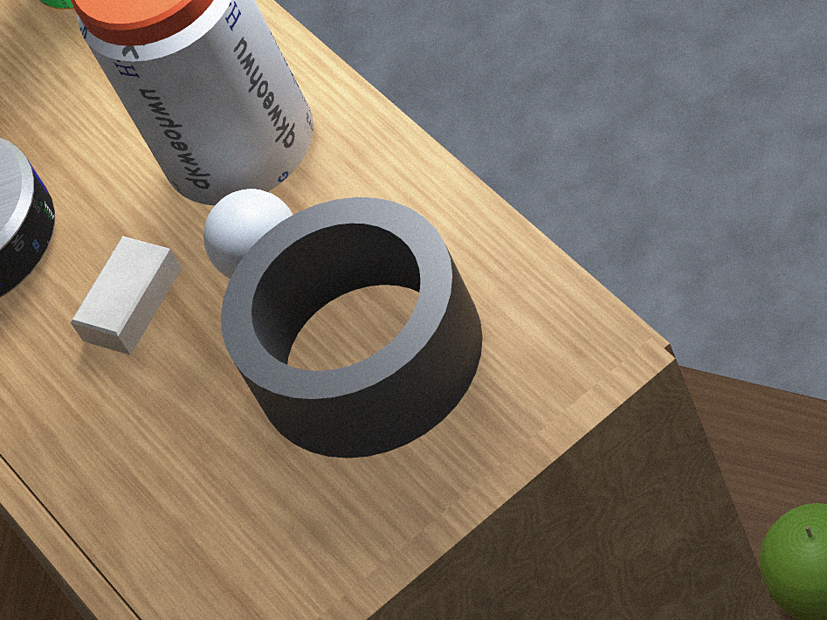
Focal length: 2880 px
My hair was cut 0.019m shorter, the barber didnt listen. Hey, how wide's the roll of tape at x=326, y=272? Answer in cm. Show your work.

Depth ~ 121.9 cm
Edge pixels: (248, 386), (457, 269)
Size in the image = sqrt((457 - 248)**2 + (386 - 269)**2) = 240 px
Actual size = depth * size in the image / focal length = 121.9 * 240 / 2880 = 10.2 cm
